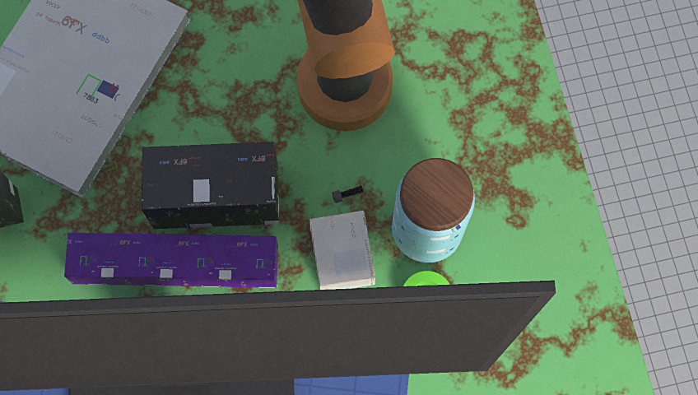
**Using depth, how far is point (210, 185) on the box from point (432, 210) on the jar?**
Close to 222 mm.

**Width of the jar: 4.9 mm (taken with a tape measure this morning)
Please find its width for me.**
About 70 mm, going by the photo. Is 4.9 mm a typo?

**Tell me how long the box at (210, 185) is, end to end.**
It's about 131 mm long.

